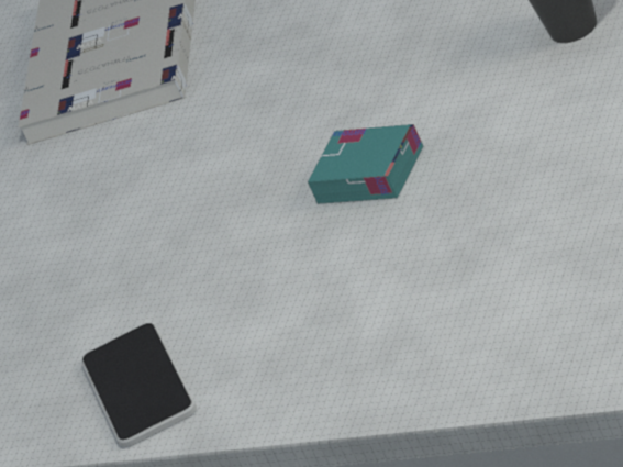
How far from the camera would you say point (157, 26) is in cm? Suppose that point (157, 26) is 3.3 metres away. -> 330 cm.
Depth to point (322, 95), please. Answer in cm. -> Around 316 cm.
